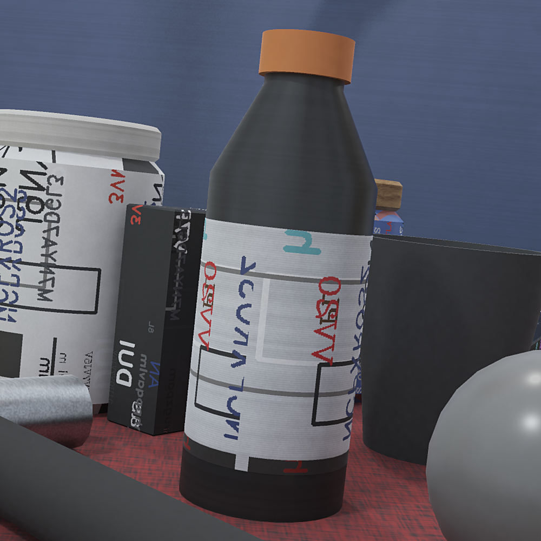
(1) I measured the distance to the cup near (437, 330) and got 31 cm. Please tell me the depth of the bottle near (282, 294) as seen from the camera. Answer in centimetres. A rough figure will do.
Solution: The camera is 24 cm from the bottle near (282, 294).
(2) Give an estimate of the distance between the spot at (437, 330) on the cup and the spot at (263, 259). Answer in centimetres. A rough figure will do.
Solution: 9 cm
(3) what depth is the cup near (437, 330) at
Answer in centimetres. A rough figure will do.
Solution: It's 31 cm away.
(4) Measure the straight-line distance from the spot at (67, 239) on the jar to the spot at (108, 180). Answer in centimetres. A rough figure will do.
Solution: It comes to 2 cm.
